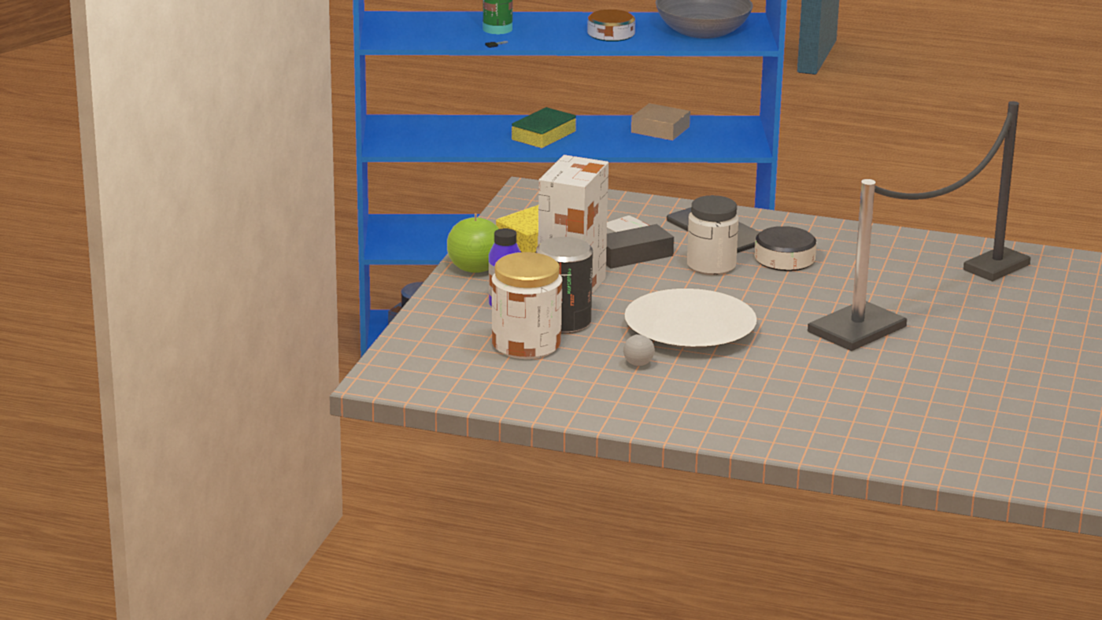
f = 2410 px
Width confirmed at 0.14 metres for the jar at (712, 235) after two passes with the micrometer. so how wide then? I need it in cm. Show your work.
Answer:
Actual size ≈ 14.0 cm (your figure)
There's nothing to calculate: the width is 14.0 cm.
